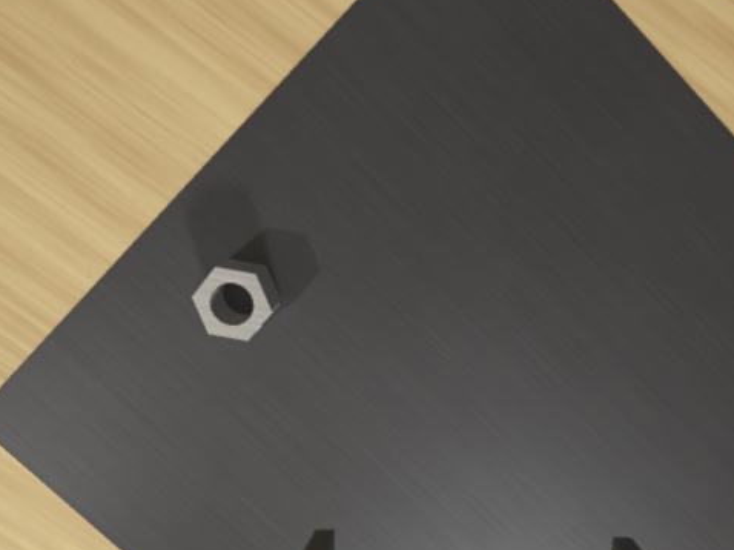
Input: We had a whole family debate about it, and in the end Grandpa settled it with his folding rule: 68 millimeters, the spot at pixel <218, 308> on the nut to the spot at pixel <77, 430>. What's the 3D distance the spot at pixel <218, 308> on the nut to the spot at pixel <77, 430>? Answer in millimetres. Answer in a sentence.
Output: Measured in 3D, the distance from the spot at pixel <218, 308> on the nut to the spot at pixel <77, 430> is 68 mm.
